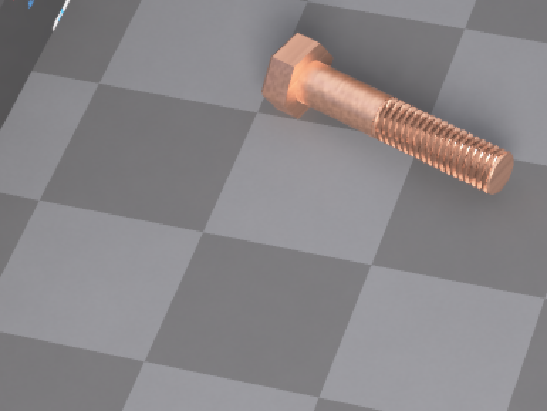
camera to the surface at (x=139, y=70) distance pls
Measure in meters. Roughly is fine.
0.51

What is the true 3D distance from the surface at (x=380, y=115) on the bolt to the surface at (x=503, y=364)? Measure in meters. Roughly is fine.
0.05

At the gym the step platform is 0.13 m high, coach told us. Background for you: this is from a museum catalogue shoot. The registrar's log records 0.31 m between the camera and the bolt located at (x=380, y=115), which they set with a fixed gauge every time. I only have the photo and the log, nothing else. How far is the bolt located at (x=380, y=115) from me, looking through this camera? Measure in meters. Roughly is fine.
0.31

